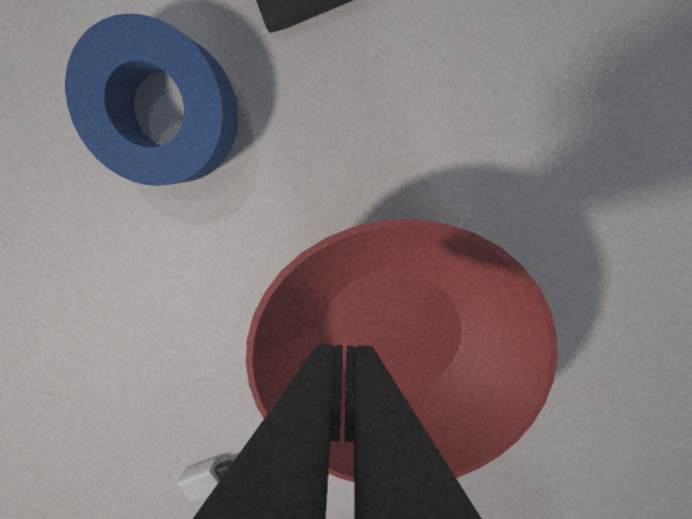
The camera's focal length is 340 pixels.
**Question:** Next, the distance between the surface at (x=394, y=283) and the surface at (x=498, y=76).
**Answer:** 4.1in

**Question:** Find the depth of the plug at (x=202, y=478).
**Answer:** 8in

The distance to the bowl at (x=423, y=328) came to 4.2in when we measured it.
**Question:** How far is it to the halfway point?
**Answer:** 2.1in

